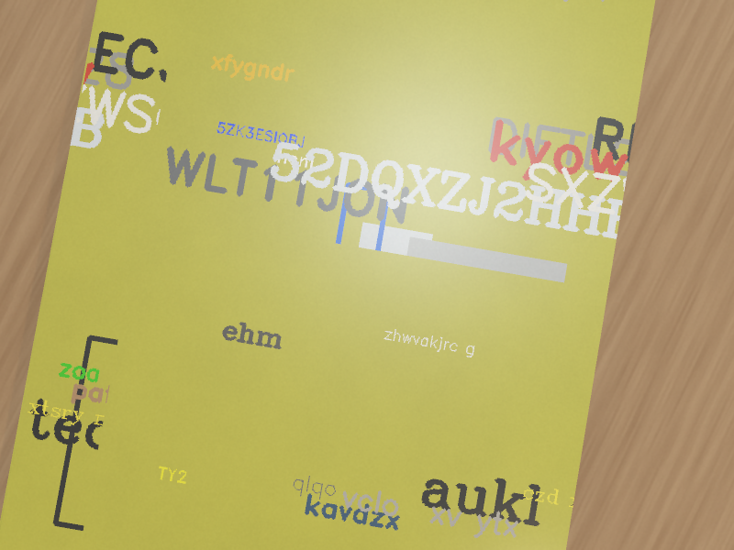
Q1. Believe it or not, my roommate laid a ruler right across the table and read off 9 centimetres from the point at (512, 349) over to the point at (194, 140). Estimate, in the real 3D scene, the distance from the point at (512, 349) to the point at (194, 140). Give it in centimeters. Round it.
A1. 9 centimetres.

